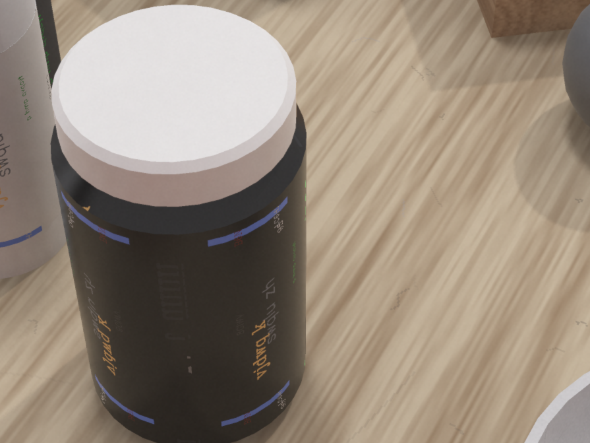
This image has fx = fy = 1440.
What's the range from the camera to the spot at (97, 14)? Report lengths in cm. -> 54.5
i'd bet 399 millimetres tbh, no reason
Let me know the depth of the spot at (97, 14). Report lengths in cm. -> 54.5
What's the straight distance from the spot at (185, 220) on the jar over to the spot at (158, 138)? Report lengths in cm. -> 2.1
